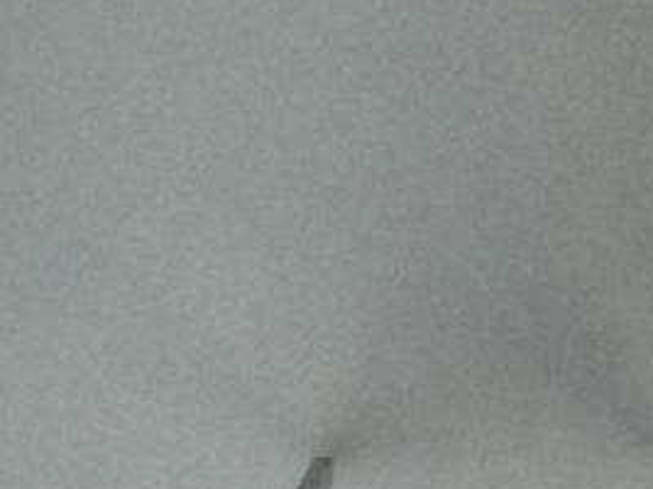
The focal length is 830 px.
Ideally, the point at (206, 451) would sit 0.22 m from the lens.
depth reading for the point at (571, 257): 0.142 m
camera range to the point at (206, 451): 0.159 m
